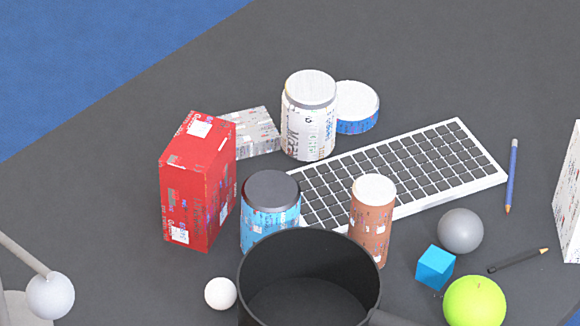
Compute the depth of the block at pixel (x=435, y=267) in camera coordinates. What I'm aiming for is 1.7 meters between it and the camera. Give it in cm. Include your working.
Real span ≈ 4.4 cm
Endpoints: (419, 259), (450, 275)
Span in the image = sqrt((450 - 419)^2 + (275 - 259)^2) = 35 px
Focal length ≈ 1140 px
Depth = focal length * real span / span in the image = 1140 * 4.4 / 35 = 143.3 cm
